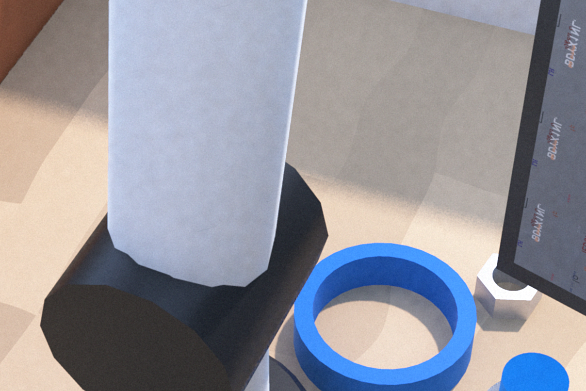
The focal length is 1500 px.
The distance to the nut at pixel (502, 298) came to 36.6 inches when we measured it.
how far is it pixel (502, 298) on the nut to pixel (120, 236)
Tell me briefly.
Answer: Pixel (502, 298) on the nut and pixel (120, 236) are 12.8 inches apart.
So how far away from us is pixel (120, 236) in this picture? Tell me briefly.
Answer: The distance between the lens and pixel (120, 236) is 26.9 inches.
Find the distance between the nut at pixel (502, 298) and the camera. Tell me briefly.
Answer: Seen from the camera, the nut at pixel (502, 298) lies at a depth of 36.6 inches.
